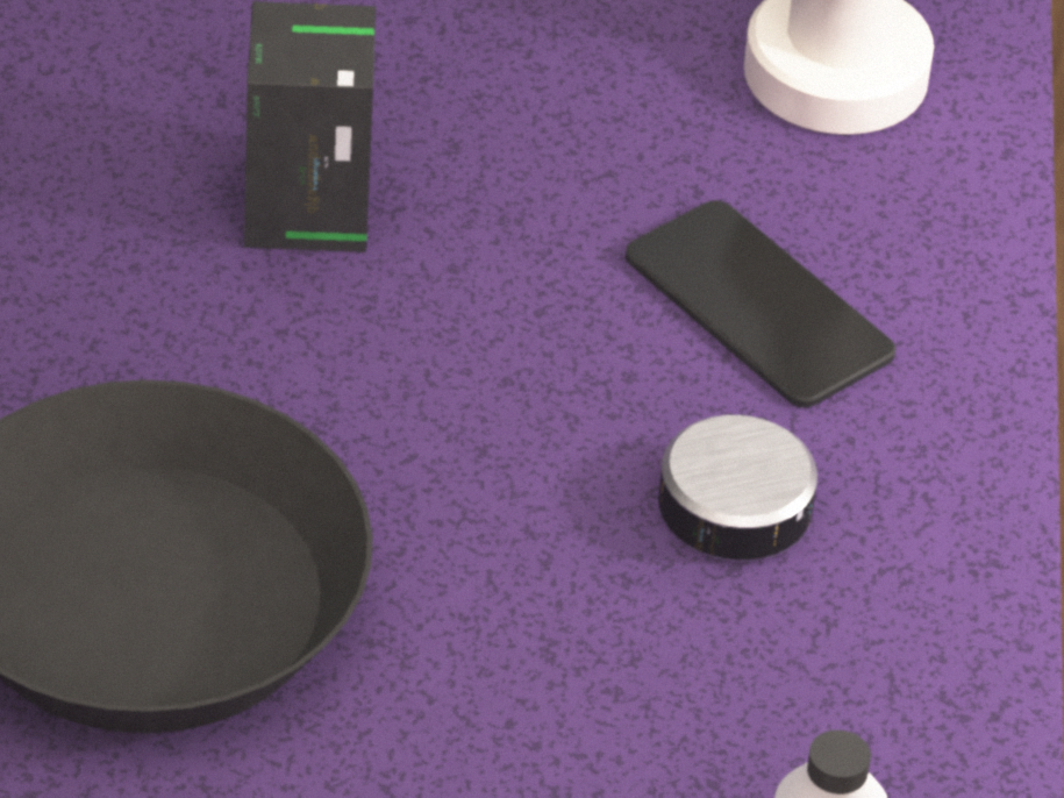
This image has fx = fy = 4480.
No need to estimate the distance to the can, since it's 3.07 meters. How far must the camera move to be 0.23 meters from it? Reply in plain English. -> Going by the figure you gave, it's 2.84 meters.
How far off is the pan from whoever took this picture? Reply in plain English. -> 3.06 meters from the camera.
